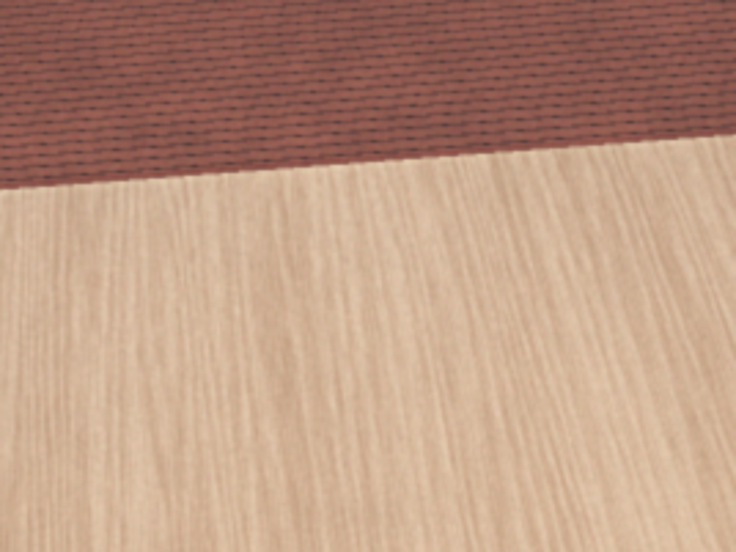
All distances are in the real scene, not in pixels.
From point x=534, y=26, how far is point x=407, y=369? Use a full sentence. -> The 3D distance between point x=534, y=26 and point x=407, y=369 comes to 1154 mm.
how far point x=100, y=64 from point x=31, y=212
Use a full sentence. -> Point x=100, y=64 and point x=31, y=212 are 1055 mm apart.
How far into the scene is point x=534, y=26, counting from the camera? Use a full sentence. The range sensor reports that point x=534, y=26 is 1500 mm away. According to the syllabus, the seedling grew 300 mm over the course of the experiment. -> Along the camera's viewing axis, point x=534, y=26 is 1500 mm out.
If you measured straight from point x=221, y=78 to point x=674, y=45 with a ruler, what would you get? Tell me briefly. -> Straight-line distance, point x=221, y=78 to point x=674, y=45: 455 mm.
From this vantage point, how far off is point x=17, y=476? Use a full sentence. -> Relative to the camera, point x=17, y=476 sits at a depth of 330 mm.
